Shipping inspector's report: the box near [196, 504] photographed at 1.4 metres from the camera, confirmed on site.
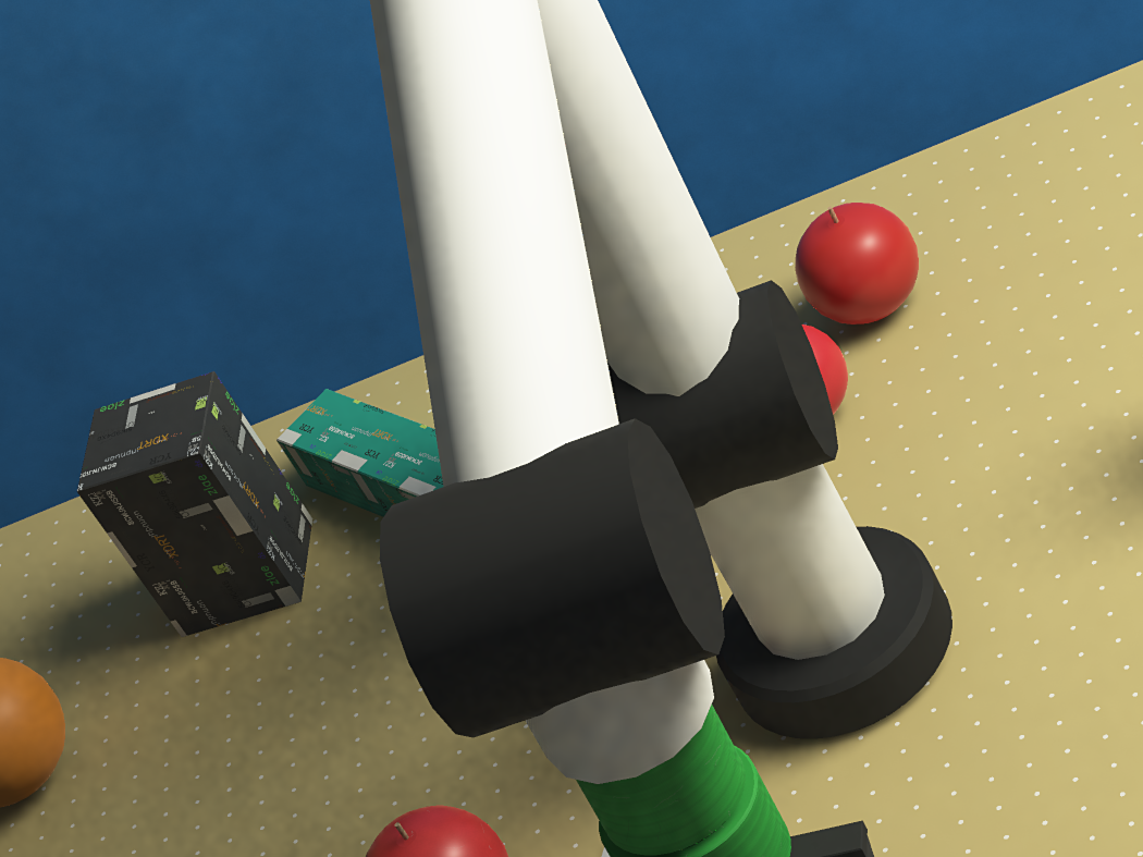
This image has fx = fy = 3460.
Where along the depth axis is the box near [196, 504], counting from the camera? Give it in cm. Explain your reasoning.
Distance from the camera ≈ 140.0 cm (as stated)
No estimate is needed, so the answer is 140.0 cm.
